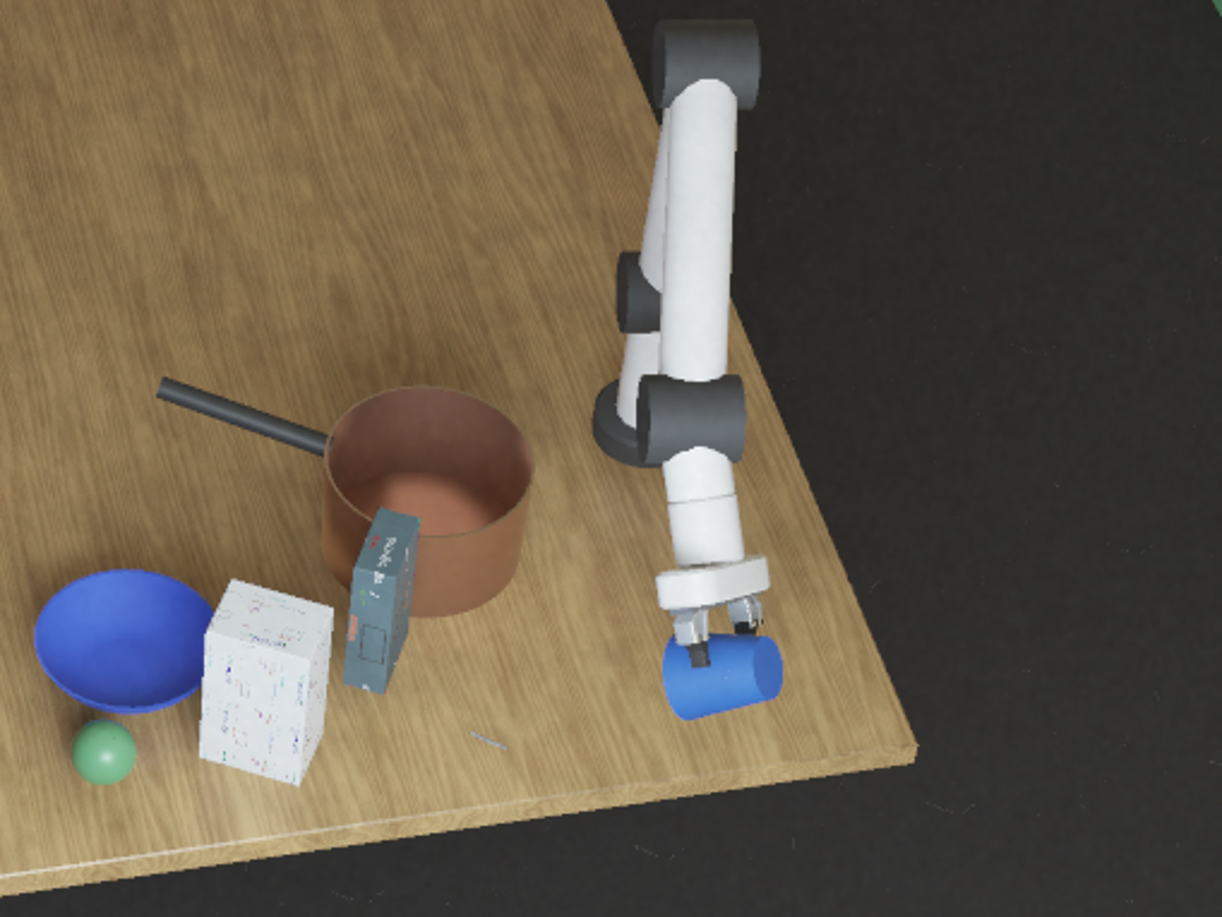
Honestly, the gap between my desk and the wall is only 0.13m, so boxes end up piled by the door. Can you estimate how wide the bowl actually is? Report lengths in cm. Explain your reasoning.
Distance from the camera: about 385.5 cm
Opposite edges: (36, 627), (202, 652)
Span in pixels = sqrt((202 - 36)^2 + (652 - 627)^2) = 168 px
Focal length: about 4150 px
Physical span = distance from the camera * span in pixels / focal length = 385.5 * 168 / 4150 = 15.6 cm
